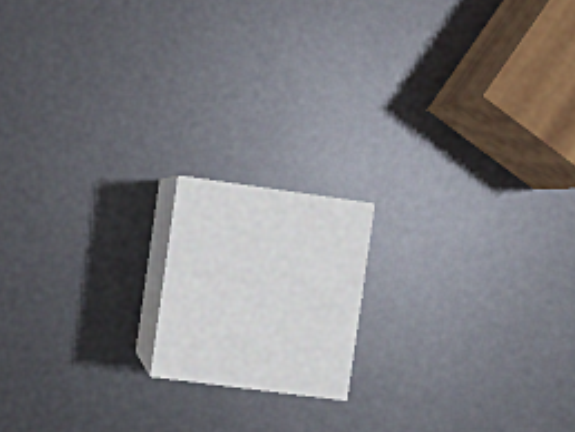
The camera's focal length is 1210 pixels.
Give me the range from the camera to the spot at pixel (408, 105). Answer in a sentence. The distance between the lens and the spot at pixel (408, 105) is 25.8 cm.
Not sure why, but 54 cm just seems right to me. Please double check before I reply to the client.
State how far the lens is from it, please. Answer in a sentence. In camera coordinates, the spot at pixel (408, 105) has a depth of 25.8 cm.
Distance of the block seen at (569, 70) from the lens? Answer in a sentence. Relative to the camera, the block seen at (569, 70) sits at a depth of 22.9 cm.
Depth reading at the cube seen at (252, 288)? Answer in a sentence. The distance from the camera to the cube seen at (252, 288) is 21.5 cm.
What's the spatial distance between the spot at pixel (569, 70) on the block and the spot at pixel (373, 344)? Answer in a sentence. From the spot at pixel (569, 70) on the block to the spot at pixel (373, 344) it is 6.9 cm.
